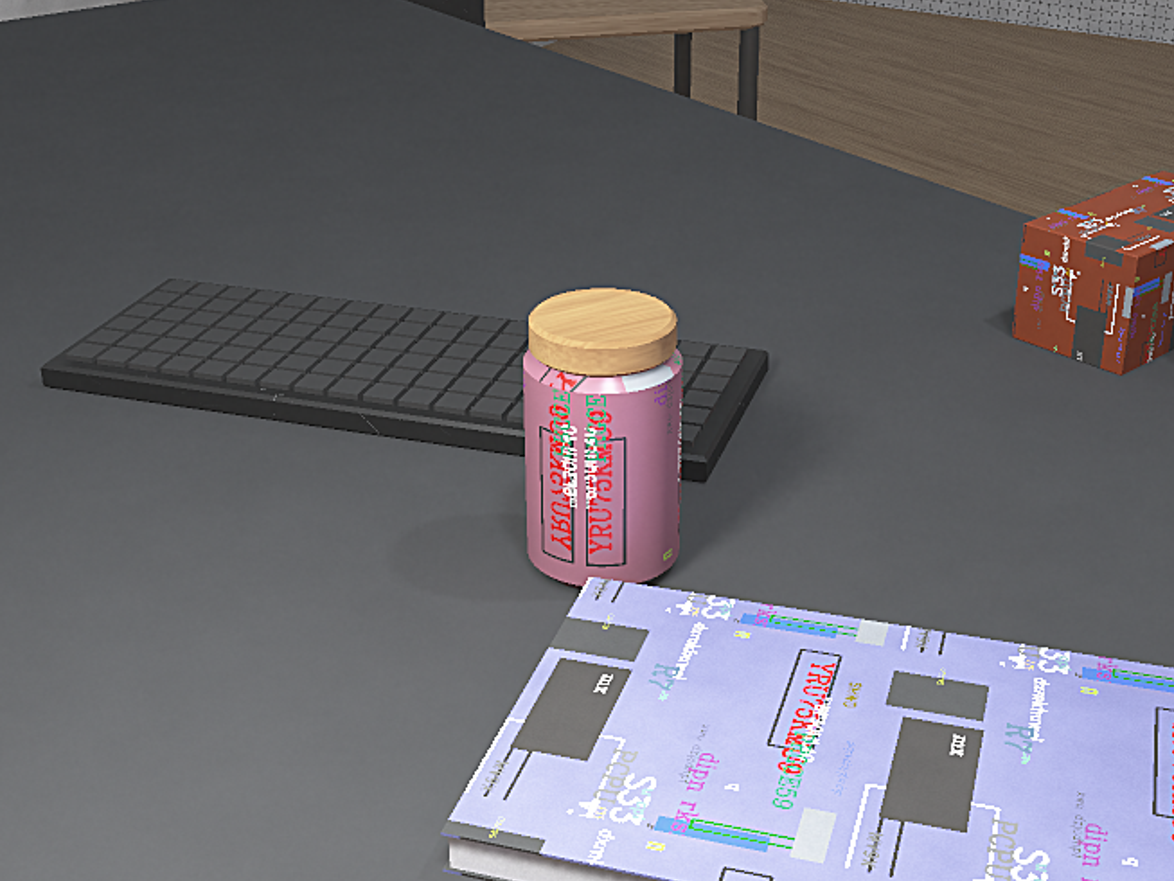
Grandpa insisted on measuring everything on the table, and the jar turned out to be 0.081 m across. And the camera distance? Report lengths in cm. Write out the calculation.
Real size ≈ 8.1 cm (given)
Endpoints: (525, 438), (680, 438)
Apparent size = 680 - 525 = 155 px
Focal length ≈ 1730 px
Depth = focal length · real size / apparent size = 1730 · 8.1 / 155 = 90.4 cm
